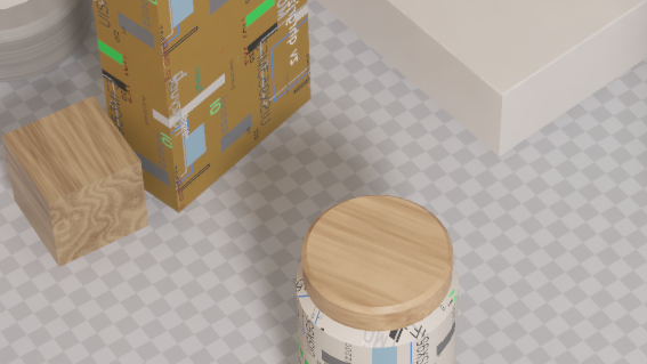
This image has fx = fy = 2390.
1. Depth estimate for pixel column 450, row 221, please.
1076 millimeters
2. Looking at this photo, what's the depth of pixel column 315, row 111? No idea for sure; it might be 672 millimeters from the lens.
1121 millimeters
